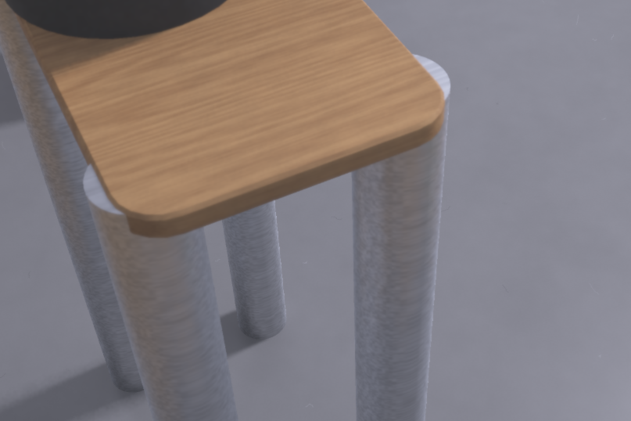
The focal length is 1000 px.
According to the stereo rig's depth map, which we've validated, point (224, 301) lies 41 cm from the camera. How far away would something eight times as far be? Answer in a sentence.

It works out to 328 cm.

